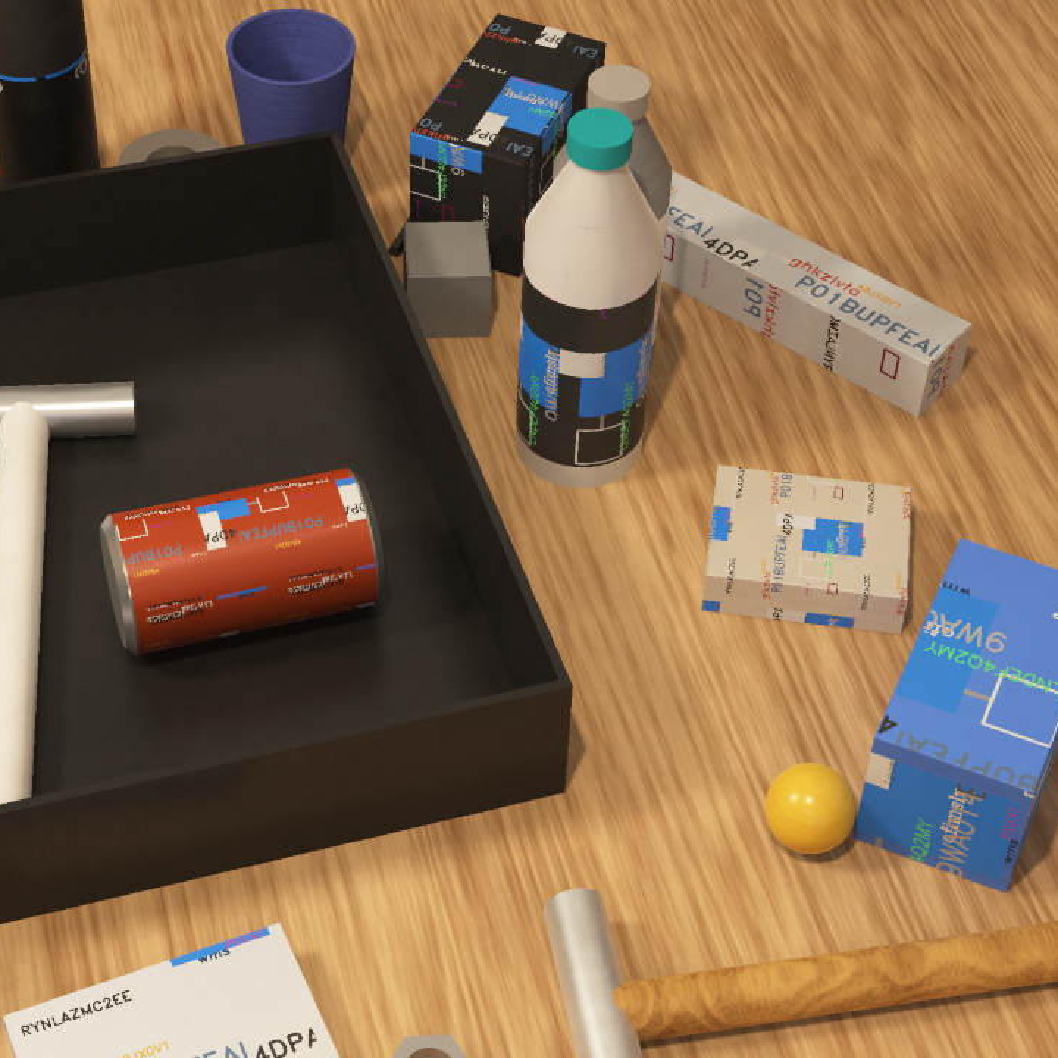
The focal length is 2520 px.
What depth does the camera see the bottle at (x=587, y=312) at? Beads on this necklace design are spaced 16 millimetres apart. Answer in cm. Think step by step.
True size: about 6.3 cm
Edges: (522, 293), (654, 301)
Size in pixels = sqrt((654 - 522)^2 + (301 - 293)^2) = 132 px
Distance from the camera = focal length * true size / size in pixels = 2520 * 6.3 / 132 = 120.3 cm
